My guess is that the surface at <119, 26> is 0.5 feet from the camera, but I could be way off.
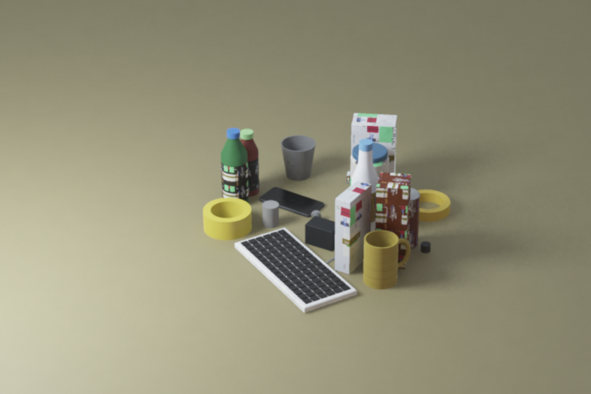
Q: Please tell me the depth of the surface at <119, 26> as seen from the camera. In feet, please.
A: 14.3 feet.
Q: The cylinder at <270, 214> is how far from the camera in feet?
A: 11 feet.
